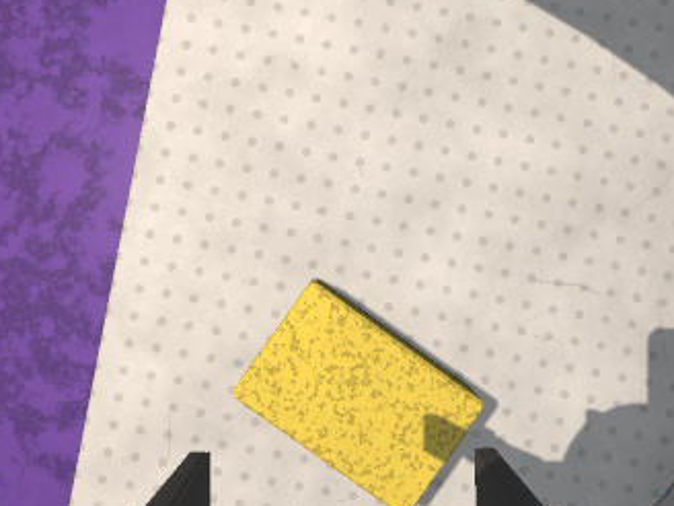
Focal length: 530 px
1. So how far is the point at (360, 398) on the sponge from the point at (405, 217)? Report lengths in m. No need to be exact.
Around 0.1 m, point to point.
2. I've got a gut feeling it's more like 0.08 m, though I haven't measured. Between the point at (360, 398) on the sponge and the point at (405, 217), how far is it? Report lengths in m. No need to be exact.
Around 0.1 m.
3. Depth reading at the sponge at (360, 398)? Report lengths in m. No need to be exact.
It's 0.28 m away.
